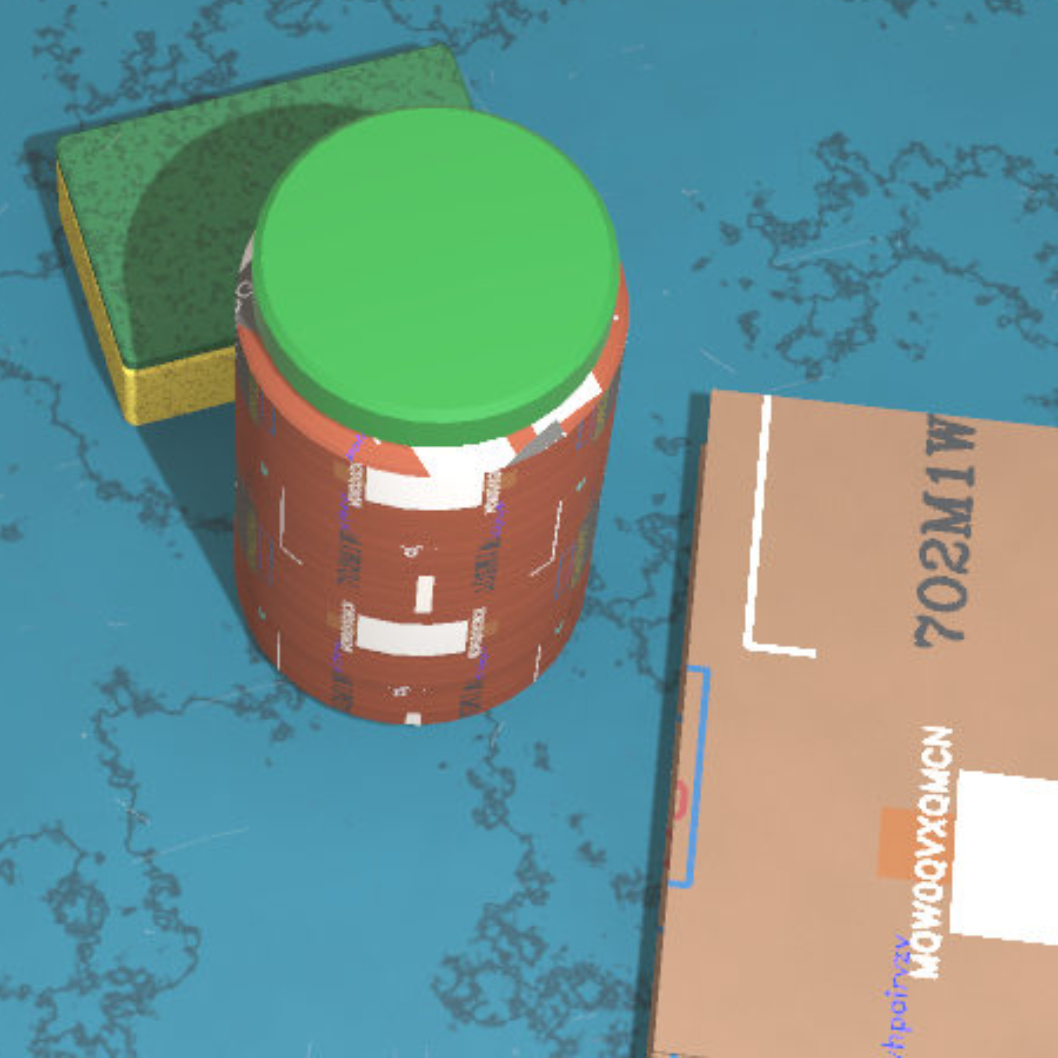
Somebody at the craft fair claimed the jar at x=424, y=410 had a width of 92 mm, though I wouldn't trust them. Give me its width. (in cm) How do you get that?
Depth: about 97.9 cm
Edges: (236, 414), (612, 414)
Span in pixels = 612 - 236 = 376 px
Focal length: about 4530 px
Physical span = depth * span in pixels / focal length = 97.9 * 376 / 4530 = 8.1 cm
